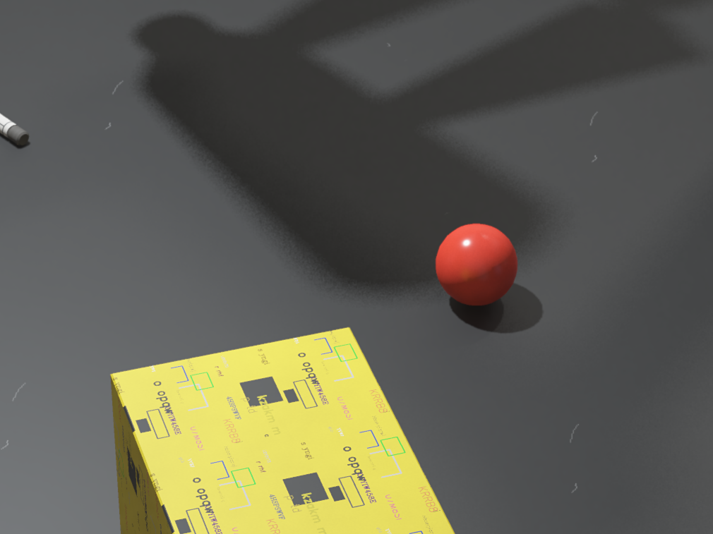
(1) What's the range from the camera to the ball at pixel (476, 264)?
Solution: 135 centimetres.
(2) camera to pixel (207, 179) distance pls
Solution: Depth: 146.8 centimetres.
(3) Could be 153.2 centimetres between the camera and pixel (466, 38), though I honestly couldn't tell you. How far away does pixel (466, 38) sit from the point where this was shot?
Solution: 158.6 centimetres, roughly.
